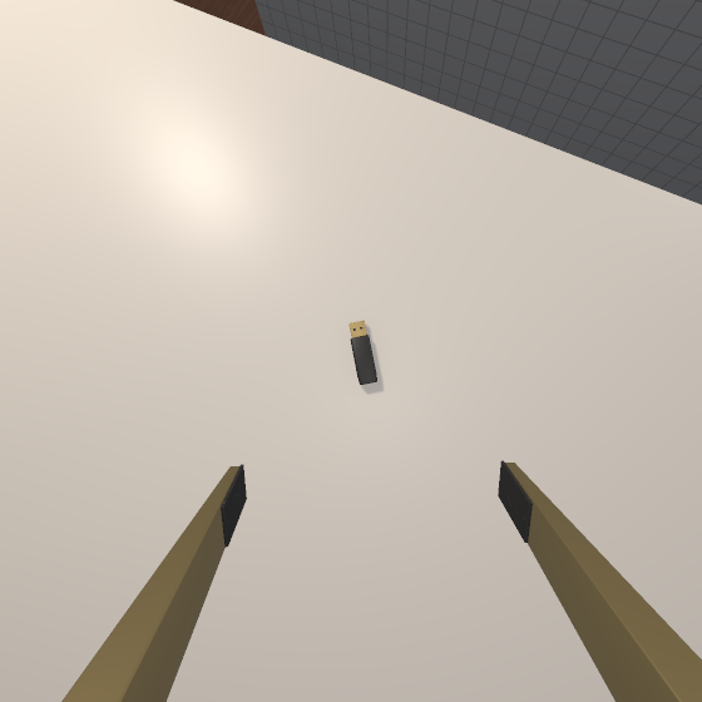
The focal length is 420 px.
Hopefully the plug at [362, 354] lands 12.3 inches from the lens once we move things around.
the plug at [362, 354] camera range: 12.2 inches
